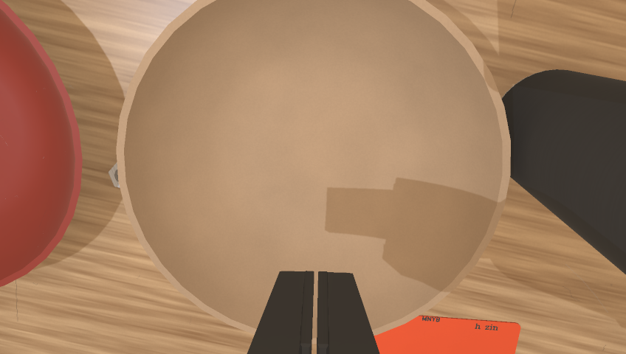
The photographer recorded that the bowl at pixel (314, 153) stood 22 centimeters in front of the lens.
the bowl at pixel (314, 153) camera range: 22 centimeters.
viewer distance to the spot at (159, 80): 18.1 centimeters.
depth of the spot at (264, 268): 22.2 centimeters.
